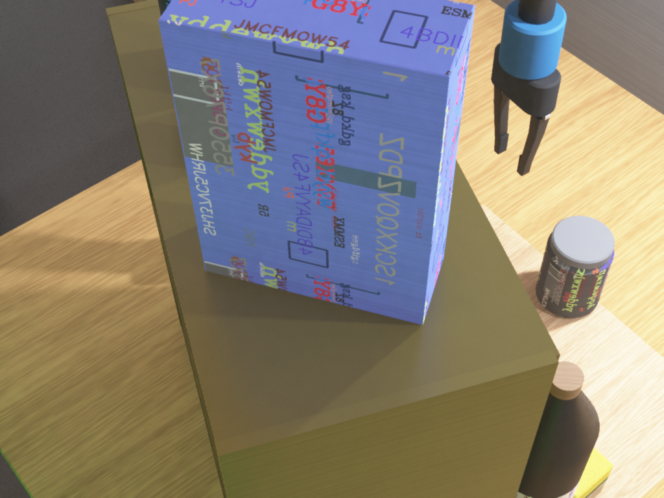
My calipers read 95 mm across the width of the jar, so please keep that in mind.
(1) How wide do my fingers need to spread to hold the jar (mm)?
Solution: 95 mm
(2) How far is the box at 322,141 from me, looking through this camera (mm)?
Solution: approx. 657 mm
